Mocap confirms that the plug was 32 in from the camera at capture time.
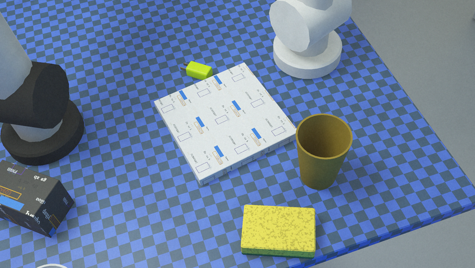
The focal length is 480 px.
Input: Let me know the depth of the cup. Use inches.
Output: 27.1 in
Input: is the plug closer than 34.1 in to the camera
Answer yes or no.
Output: Yes
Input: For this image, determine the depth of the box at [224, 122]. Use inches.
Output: 29.4 in
